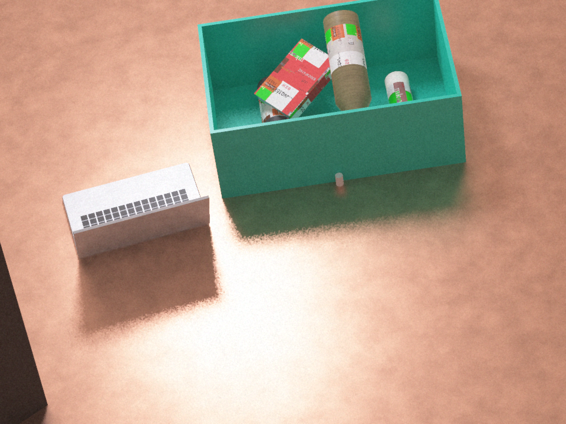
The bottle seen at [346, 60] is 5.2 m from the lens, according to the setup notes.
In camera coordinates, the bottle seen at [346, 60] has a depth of 5.2 m.
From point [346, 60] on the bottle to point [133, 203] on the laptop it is 0.6 m.
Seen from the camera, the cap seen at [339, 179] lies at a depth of 5.2 m.
